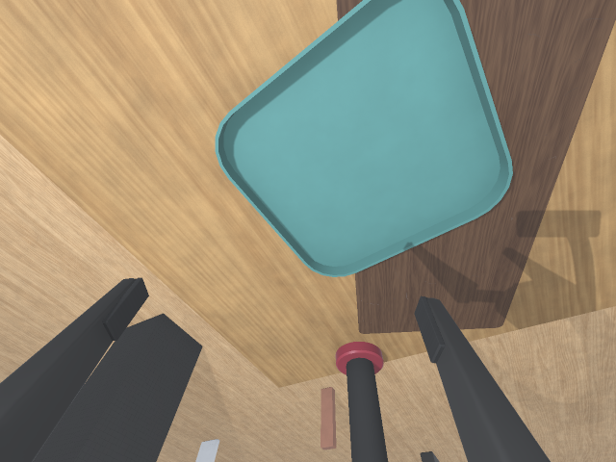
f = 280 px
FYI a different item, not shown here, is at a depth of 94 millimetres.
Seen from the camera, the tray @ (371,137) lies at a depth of 311 millimetres.
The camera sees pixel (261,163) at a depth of 335 millimetres.
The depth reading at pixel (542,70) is 272 millimetres.
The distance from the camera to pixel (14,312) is 1611 millimetres.
